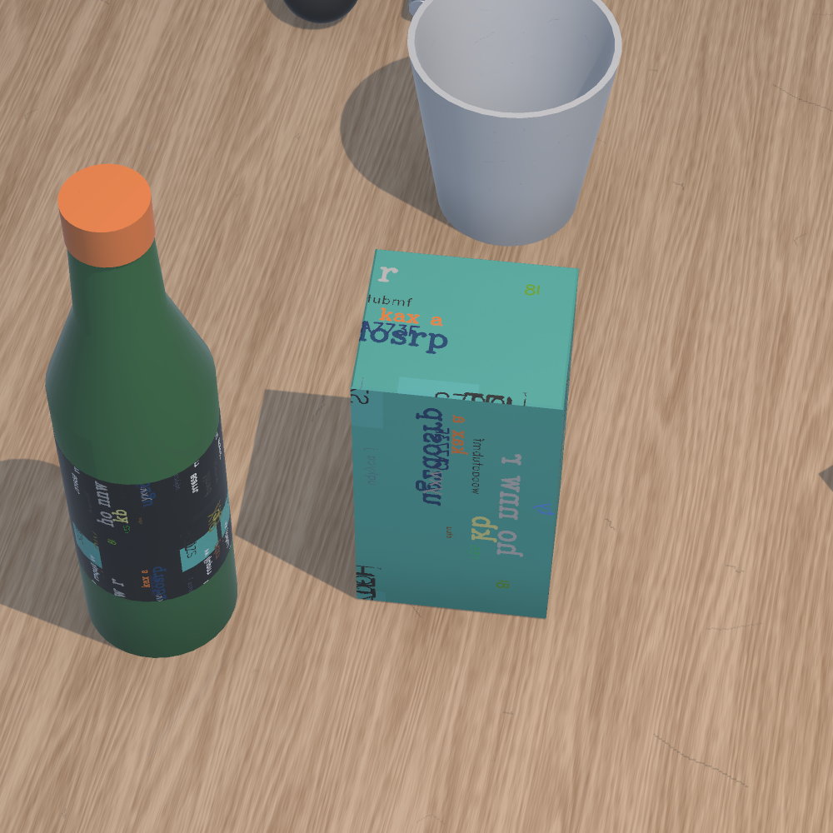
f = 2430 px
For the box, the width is 7.6 cm.
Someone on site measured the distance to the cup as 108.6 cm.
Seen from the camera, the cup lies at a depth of 108.6 cm.
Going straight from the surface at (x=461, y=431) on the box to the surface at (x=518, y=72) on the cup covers 27 cm.
